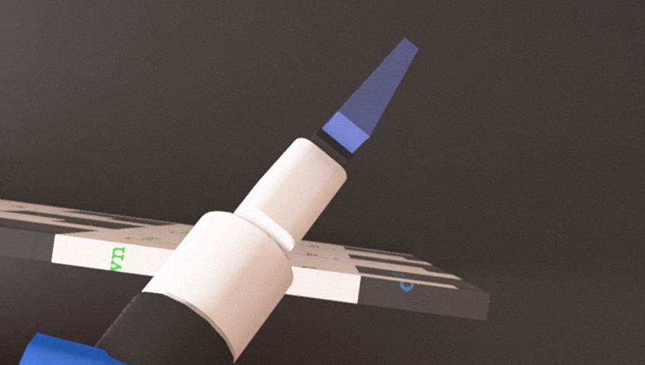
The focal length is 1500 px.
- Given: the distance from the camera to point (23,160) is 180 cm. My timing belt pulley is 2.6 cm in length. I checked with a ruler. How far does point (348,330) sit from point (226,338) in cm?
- 112.4 cm
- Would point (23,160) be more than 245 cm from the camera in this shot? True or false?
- false
